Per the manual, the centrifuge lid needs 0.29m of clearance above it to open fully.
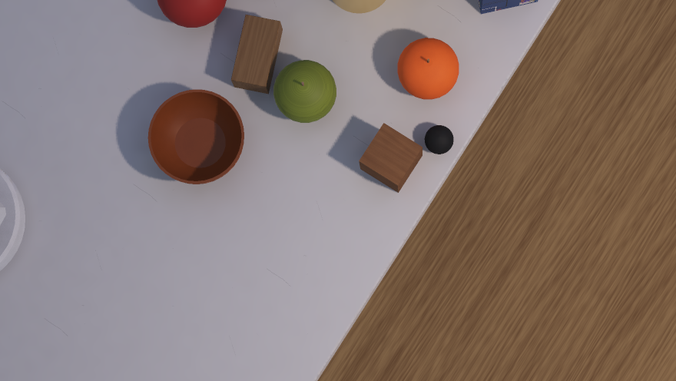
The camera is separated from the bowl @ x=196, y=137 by 2m.
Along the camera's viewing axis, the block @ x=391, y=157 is 2m out.
